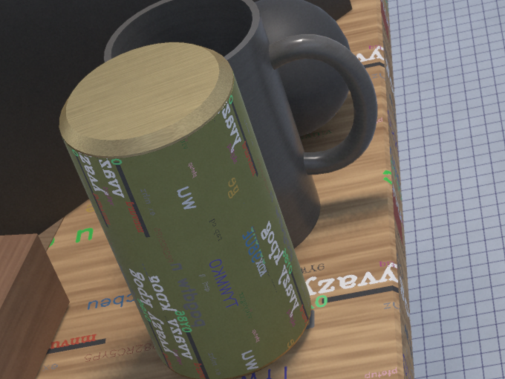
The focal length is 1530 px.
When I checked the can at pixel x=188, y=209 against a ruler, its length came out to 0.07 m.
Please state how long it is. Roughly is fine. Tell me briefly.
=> According to the information above, 0.07 m.
